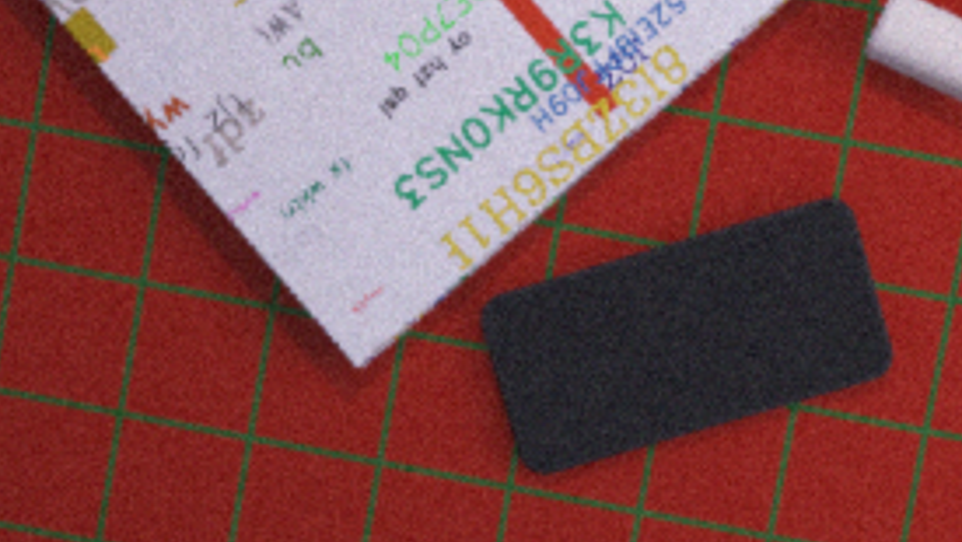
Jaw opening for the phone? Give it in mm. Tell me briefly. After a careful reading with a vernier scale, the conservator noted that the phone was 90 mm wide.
90 mm wide.
